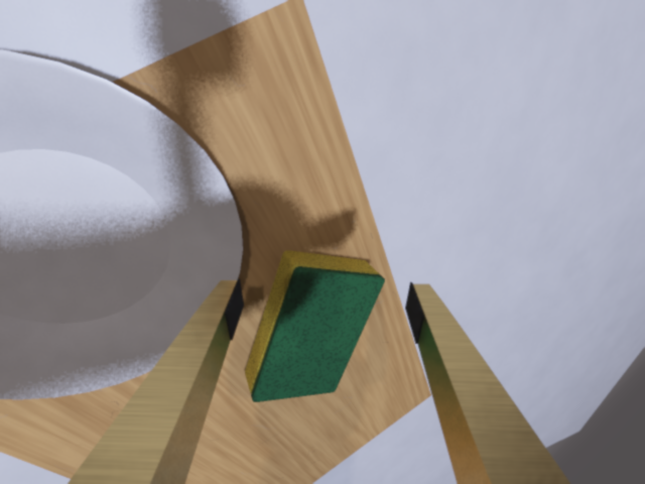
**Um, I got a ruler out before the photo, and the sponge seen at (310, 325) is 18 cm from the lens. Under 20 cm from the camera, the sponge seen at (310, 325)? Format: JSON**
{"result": true}

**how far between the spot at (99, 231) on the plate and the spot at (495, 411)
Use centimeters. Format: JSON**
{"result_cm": 15.4}

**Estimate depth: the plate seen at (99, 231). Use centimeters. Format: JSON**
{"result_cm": 13.4}

